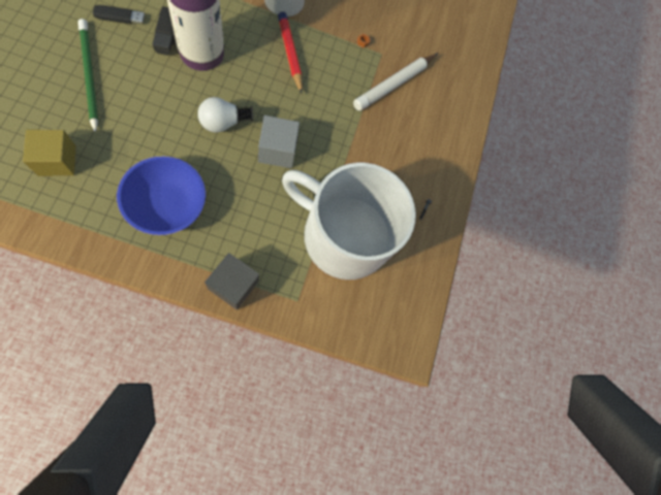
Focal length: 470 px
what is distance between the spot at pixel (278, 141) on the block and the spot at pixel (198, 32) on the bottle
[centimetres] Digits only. 12.8
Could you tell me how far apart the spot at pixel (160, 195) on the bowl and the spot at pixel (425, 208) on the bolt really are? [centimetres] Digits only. 26.9
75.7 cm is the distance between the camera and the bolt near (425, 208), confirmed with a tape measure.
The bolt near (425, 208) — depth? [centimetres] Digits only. 75.7
